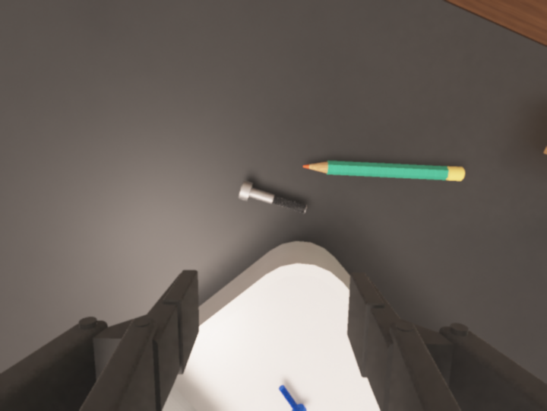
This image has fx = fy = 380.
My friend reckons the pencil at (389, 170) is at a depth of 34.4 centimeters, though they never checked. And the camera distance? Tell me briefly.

The depth is 29.2 centimeters.

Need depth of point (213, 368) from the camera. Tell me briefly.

It's roughly 34.2 centimeters from the lens.

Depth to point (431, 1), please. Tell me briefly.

It's about 27.6 centimeters away.

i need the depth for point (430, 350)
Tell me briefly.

10.3 centimeters.

